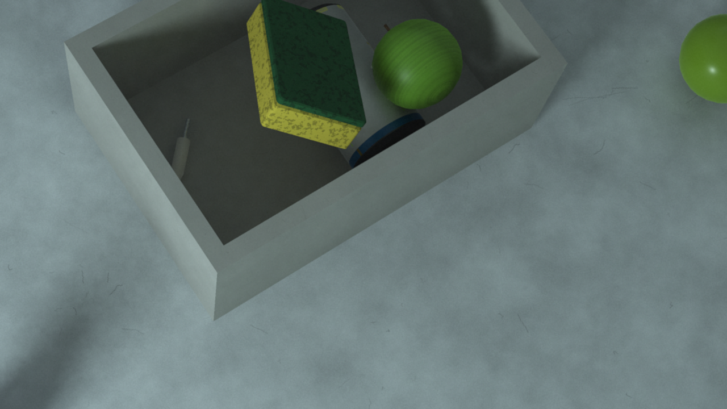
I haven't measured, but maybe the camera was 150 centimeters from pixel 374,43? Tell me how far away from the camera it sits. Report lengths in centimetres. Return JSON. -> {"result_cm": 119.6}
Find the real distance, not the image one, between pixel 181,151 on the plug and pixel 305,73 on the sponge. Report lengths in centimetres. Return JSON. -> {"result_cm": 15}
